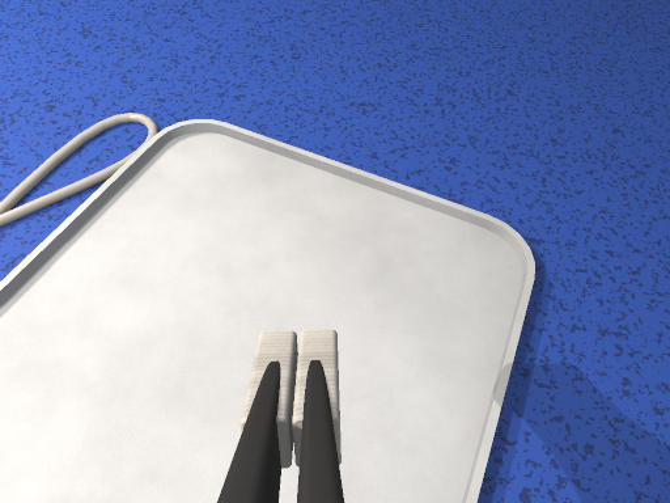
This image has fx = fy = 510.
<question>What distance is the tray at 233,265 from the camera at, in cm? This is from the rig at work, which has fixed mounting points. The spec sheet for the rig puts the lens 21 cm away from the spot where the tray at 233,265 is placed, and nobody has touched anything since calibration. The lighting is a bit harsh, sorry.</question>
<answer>No need to estimate: it's 21 cm.</answer>
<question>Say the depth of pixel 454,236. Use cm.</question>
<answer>23 cm from the camera.</answer>
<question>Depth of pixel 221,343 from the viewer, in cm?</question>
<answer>Depth: 19 cm.</answer>
